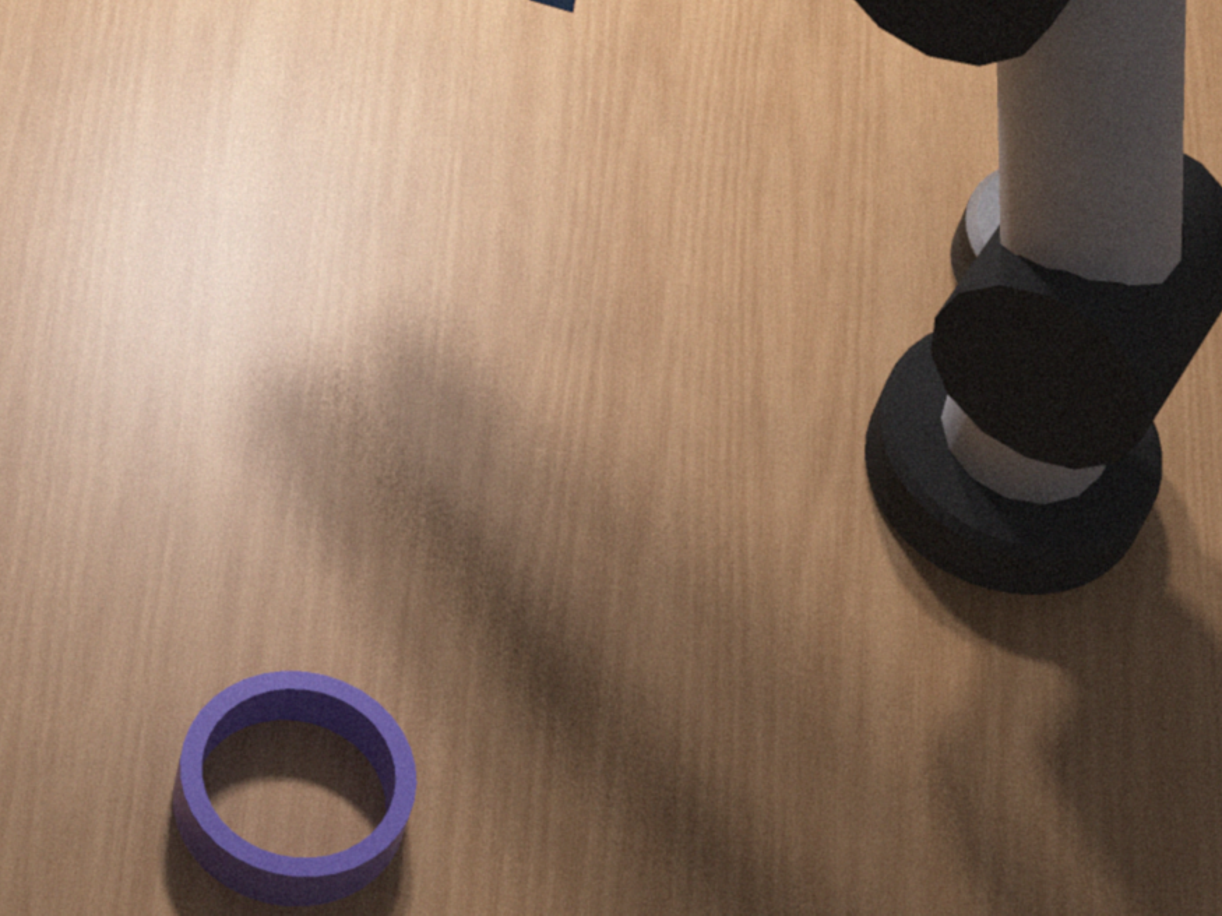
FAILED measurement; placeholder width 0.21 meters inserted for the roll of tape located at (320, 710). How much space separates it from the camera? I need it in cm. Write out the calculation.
Physical size: about 9.1 cm
Edges: (182, 751), (406, 826)
Apparent size = sqrt((406 - 182)^2 + (826 - 751)^2) = 236 px
Focal length: about 4090 px
Depth = focal length * physical size / apparent size = 4090 * 9.1 / 236 = 157.7 cm
